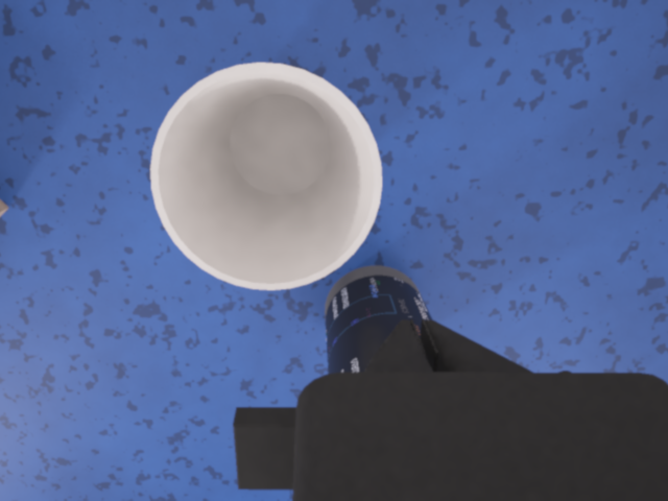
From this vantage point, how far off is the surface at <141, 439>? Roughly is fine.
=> 36 cm
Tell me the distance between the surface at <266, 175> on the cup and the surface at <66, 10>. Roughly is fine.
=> 14 cm
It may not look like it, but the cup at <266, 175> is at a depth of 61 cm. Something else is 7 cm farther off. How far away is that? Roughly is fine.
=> 68 cm
